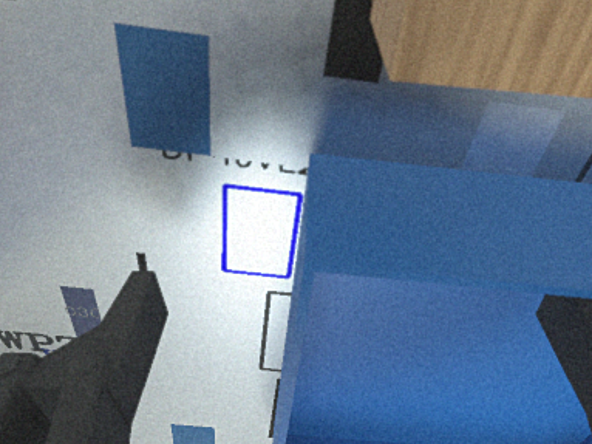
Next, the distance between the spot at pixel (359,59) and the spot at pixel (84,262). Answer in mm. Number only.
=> 102
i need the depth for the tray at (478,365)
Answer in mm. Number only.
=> 157
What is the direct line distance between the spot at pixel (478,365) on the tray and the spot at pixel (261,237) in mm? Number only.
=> 95
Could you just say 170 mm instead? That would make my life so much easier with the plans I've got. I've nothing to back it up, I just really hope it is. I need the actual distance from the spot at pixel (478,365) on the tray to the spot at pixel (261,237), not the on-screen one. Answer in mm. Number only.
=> 95
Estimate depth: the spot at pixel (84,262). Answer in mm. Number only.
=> 135
